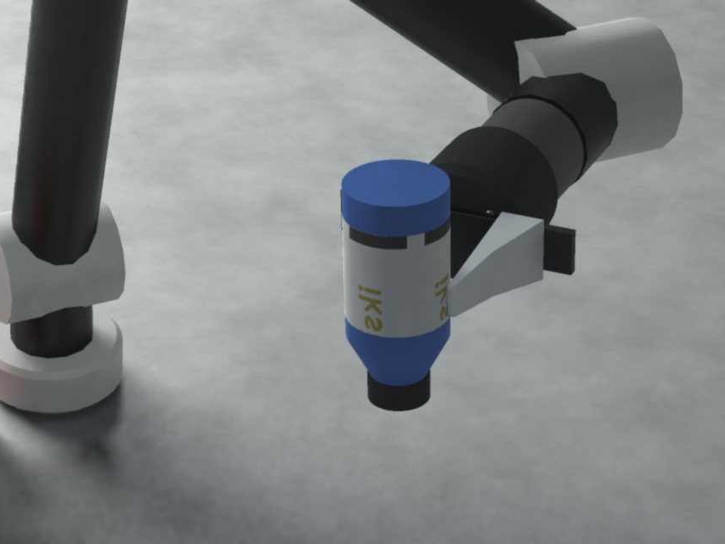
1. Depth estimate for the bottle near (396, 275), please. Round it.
104cm
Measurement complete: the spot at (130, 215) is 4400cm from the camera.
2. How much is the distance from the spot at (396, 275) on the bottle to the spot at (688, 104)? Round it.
102cm
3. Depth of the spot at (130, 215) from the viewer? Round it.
Roughly 181cm. The 4400cm figure must have the wrong number or unit.
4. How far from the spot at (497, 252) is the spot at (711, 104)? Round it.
98cm
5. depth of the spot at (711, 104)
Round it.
202cm
